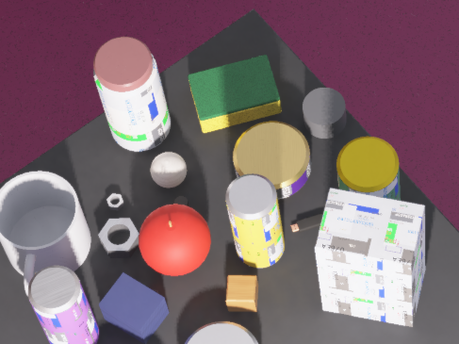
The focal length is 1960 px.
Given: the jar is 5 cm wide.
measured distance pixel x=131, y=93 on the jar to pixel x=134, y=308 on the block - 17 cm
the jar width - 5 cm
